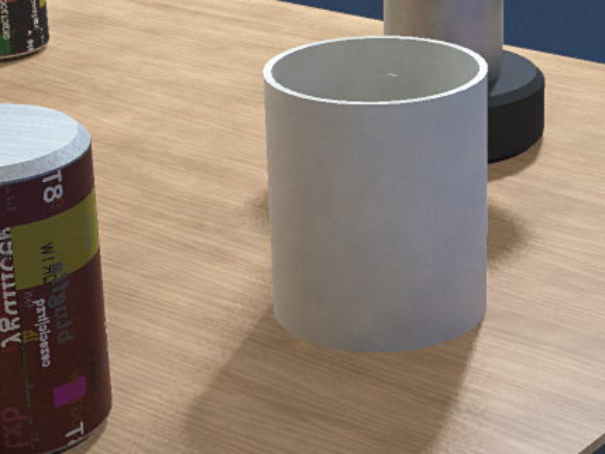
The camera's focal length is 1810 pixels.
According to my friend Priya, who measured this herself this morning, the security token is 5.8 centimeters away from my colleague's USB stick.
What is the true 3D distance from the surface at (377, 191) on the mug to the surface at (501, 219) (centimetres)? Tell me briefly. 15.8 centimeters
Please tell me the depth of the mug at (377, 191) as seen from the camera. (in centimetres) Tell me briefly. About 67.6 centimeters.
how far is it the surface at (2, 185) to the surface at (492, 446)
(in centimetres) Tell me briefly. I get 19.1 centimeters.
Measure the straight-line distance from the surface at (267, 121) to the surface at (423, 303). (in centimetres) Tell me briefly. About 9.3 centimeters, straight-line.
